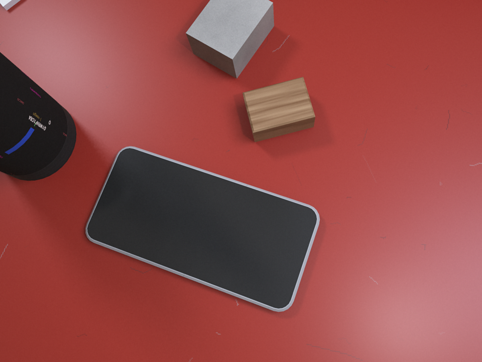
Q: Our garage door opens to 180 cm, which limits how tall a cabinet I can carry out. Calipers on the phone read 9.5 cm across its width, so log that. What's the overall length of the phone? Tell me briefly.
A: 19.7 cm.
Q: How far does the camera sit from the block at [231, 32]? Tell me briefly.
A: Depth: 42.7 cm.
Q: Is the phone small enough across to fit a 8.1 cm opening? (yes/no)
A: no
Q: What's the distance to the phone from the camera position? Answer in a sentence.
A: That's 41.2 cm.
